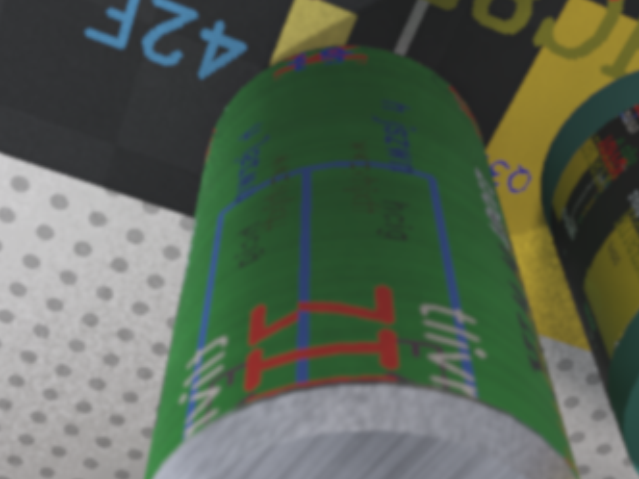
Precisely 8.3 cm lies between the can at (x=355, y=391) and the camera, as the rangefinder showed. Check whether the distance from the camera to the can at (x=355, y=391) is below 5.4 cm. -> no
